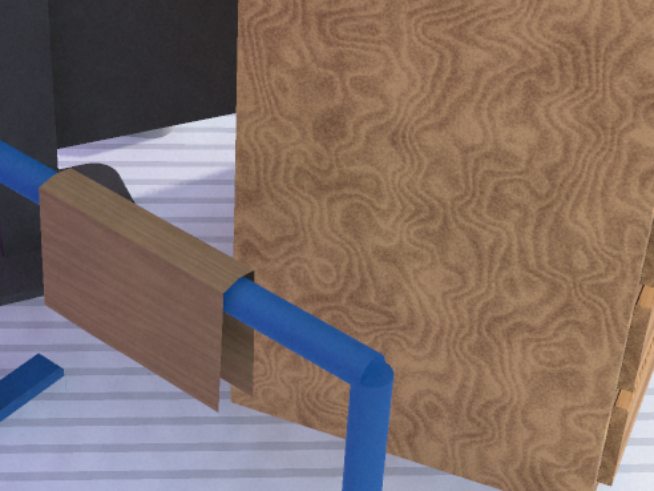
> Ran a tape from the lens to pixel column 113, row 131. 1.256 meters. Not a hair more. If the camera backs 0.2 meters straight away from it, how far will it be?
1.456 meters
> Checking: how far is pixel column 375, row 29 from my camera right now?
About 0.932 meters
